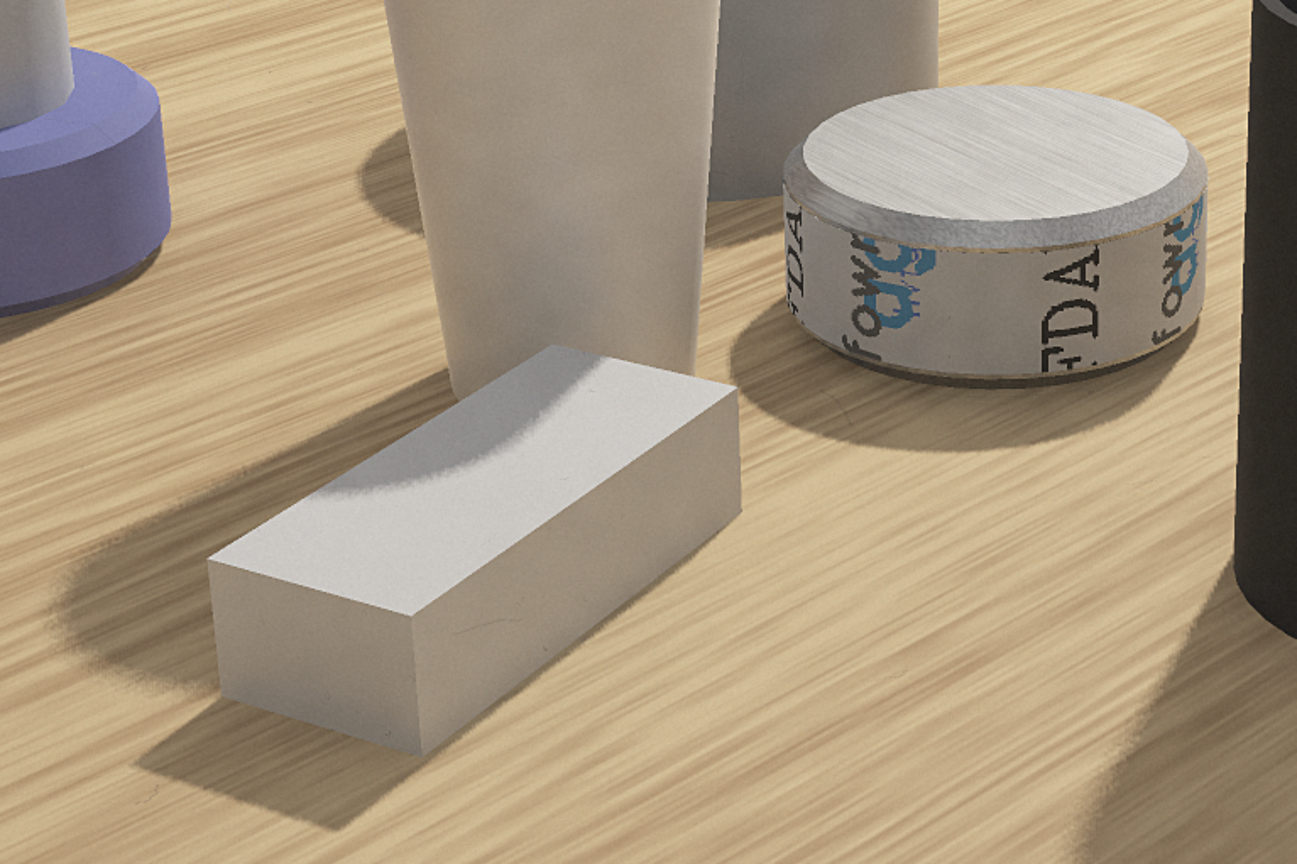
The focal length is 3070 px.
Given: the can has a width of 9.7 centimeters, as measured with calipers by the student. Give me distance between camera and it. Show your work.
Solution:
Real size ≈ 9.7 cm (from the question)
Edges: (785, 236), (1206, 236)
Size in the image = 1206 - 785 = 421 px
Distance from the camera = focal length × real size / size in the image = 3070 × 9.7 / 421 = 70.7 cm
